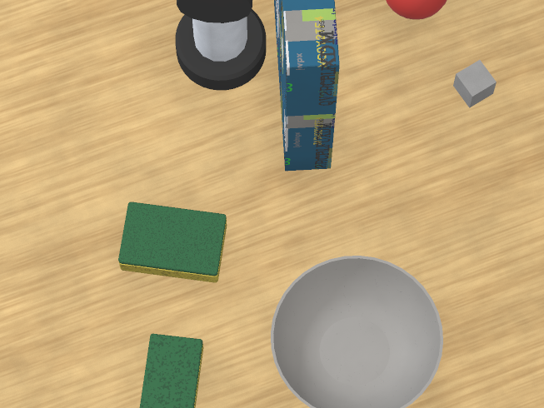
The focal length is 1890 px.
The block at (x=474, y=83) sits 2.1 m from the camera.
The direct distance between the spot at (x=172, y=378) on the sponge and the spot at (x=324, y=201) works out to 0.3 m.
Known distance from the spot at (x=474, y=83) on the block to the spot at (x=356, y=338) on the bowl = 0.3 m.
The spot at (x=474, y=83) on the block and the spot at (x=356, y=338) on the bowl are 0.3 m apart.
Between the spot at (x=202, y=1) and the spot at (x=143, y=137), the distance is 0.2 m.
